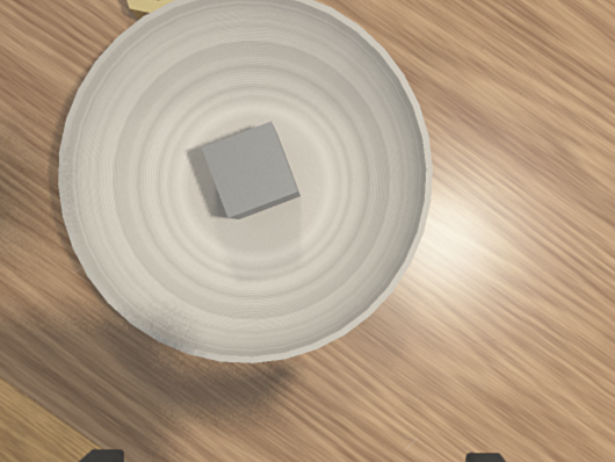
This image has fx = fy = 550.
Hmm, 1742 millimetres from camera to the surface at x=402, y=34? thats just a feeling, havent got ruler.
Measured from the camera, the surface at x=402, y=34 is 300 millimetres away.
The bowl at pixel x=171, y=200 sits 298 millimetres from the camera.
